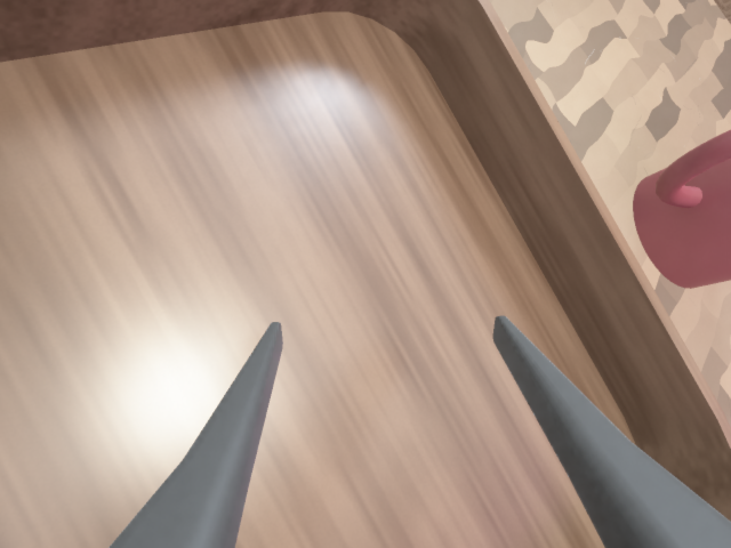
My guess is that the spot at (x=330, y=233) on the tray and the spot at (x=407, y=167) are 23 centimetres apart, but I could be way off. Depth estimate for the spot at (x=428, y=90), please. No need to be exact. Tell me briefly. Its depth is about 19 centimetres.
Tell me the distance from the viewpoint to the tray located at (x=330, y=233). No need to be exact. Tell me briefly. Roughly 15 centimetres.
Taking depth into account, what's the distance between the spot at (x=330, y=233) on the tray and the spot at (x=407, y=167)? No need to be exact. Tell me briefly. Close to 4 centimetres.
